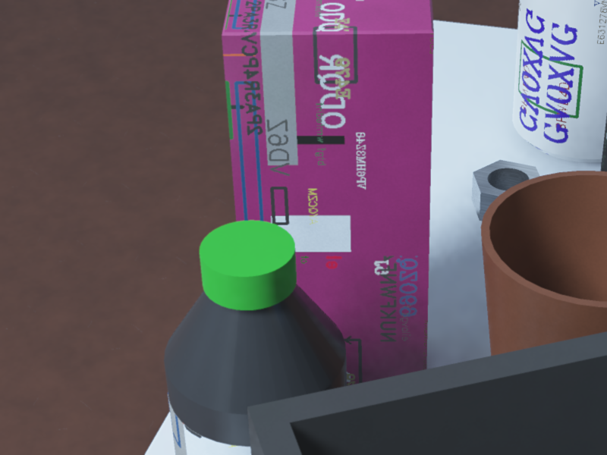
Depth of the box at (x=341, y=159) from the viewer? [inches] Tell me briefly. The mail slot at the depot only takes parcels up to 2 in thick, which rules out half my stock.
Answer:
Maybe 18.3 in.
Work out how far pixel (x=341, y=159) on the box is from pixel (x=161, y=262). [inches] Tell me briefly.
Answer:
About 57.4 in.
